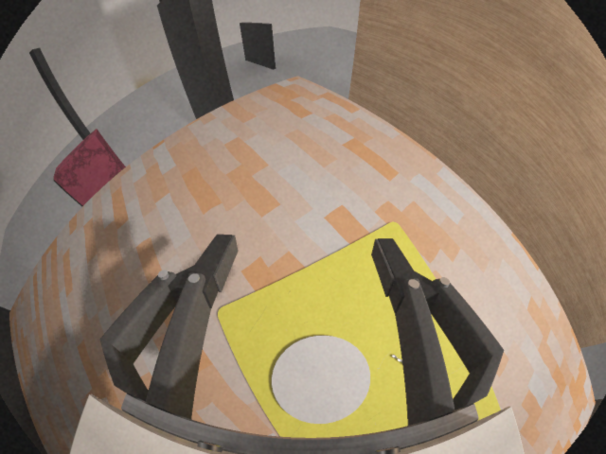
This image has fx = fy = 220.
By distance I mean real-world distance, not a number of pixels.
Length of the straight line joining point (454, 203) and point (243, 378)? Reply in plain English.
That's roughly 349 mm.
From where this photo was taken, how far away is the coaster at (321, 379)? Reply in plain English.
Estimated at 166 mm.
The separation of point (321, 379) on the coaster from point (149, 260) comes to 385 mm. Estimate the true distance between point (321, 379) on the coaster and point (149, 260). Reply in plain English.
385 mm
